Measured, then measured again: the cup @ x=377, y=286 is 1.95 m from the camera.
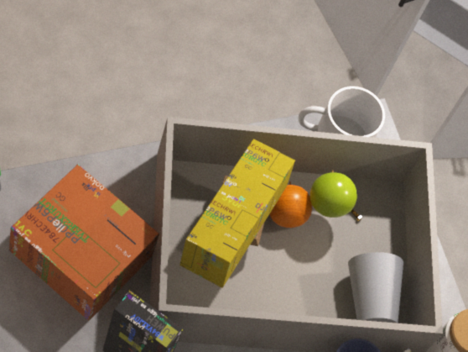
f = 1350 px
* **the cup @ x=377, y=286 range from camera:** 1.95 m
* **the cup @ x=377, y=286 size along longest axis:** 0.1 m
